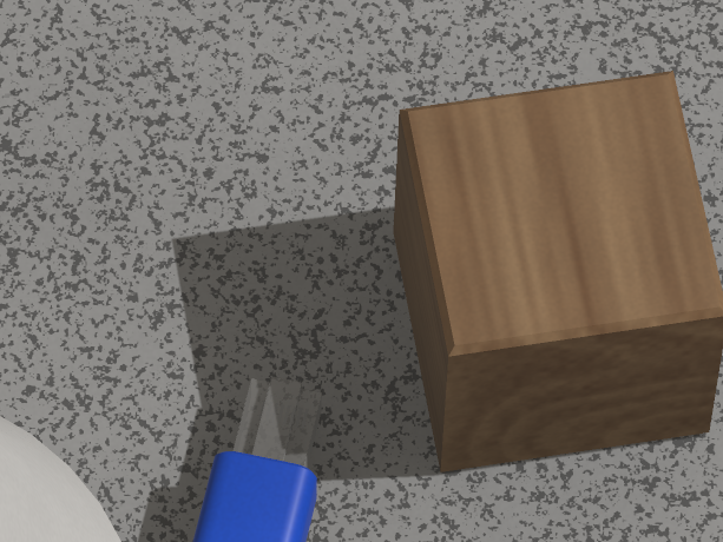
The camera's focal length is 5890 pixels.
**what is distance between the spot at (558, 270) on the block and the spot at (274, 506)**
They're about 2.4 inches apart.

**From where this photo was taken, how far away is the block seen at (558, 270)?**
Roughly 36.2 inches.

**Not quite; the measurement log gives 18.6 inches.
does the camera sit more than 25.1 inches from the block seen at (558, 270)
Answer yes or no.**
No

